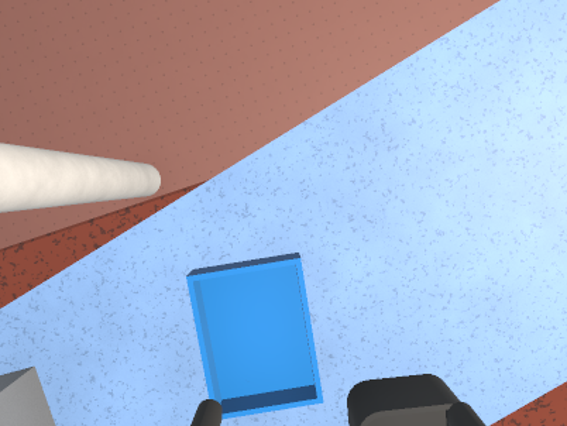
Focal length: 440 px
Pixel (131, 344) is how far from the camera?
That's 29.9 centimetres.
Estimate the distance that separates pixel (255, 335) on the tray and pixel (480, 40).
Straight line: 24.4 centimetres.
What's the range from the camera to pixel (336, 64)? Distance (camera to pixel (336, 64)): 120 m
It looks closer to 119.6 centimetres, so I'd double-check that 120 m.
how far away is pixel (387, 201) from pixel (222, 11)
Straight line: 105.4 centimetres.
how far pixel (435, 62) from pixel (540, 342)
That's roughly 20.5 centimetres.
